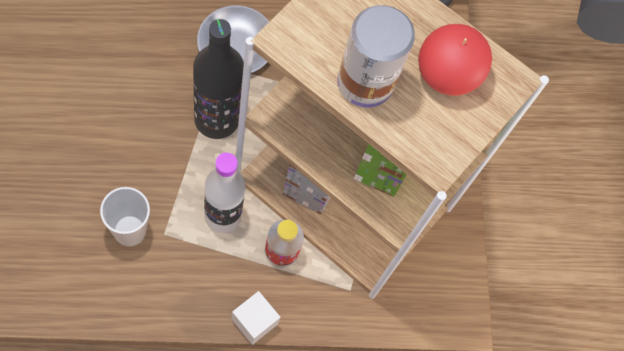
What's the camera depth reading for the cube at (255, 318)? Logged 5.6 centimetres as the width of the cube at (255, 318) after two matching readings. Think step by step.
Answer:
Real span ≈ 5.6 cm (your figure)
Opposite edges: (240, 329), (270, 305)
Span in pixels = √((270 − 240)² + (329 − 305)²) = 38 px
Focal length ≈ 970 px
Depth = focal length × real span ÷ span in pixels = 970 × 5.6 ÷ 38 = 142.9 cm
